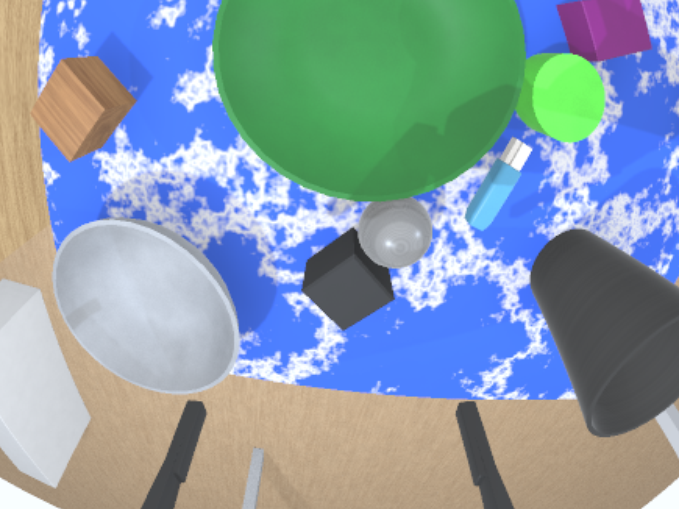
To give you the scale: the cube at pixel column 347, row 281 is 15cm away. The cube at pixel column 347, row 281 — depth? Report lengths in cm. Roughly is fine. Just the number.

15

